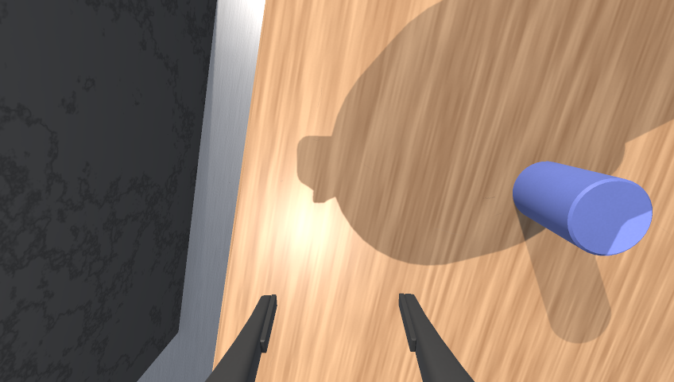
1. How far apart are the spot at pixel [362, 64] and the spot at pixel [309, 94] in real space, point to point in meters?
Around 0.03 meters.
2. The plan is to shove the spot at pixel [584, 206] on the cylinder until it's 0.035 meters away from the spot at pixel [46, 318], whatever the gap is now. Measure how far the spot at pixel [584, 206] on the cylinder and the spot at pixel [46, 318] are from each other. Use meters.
Roughly 0.716 meters.
